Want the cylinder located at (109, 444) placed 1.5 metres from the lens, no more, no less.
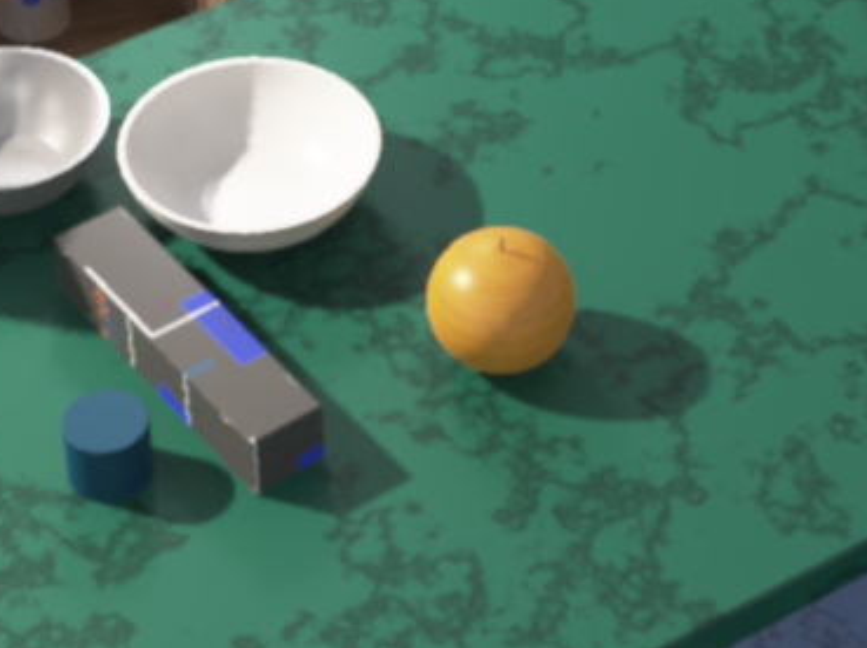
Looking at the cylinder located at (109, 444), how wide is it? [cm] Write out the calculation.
Distance ≈ 166.3 cm
Opposite edges: (64, 450), (150, 441)
Apparent size = √((150 - 64)² + (450 - 441)²) = 86 px
Focal length ≈ 3240 px
Real size = distance × apparent size / focal length = 166.3 × 86 / 3240 = 4.4 cm
